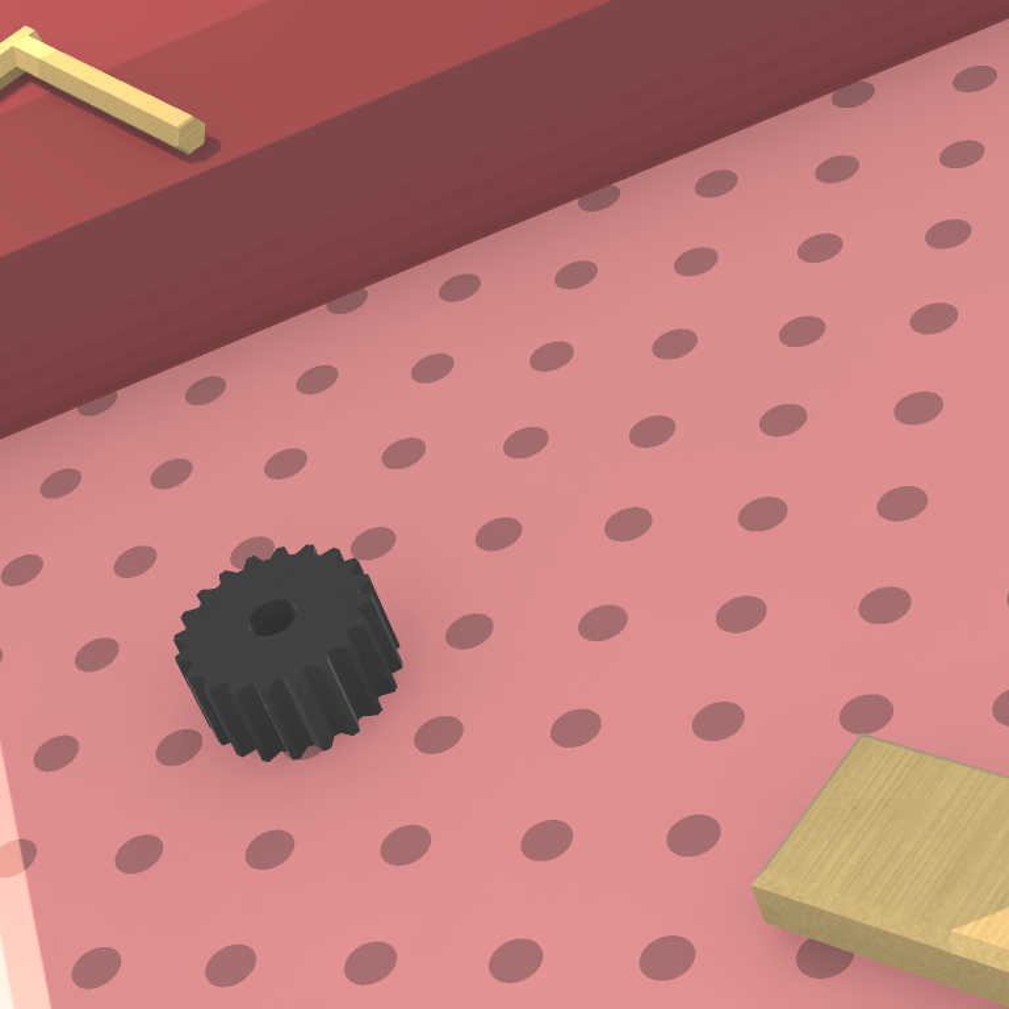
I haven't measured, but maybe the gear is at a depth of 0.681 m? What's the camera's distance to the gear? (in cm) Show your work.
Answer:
Real size ~ 3.3 cm
Opposite edges: (196, 700), (382, 605)
Apparent size = sqrt((382 - 196)**2 + (700 - 605)**2) = 209 px
Focal length ~ 3090 px
Depth = focal length * real size / apparent size = 3090 * 3.3 / 209 = 48.8 cm
